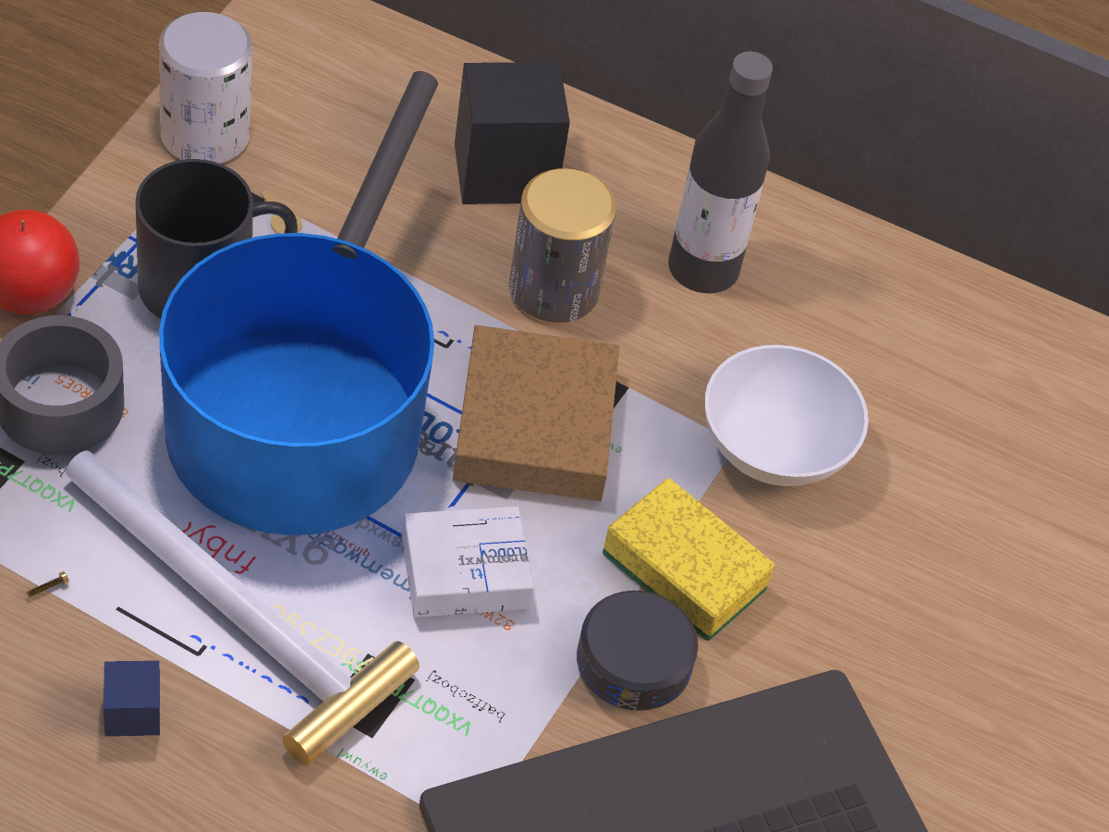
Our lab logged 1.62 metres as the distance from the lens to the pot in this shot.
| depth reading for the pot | 1.62 metres |
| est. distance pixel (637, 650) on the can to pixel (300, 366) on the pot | 0.3 metres |
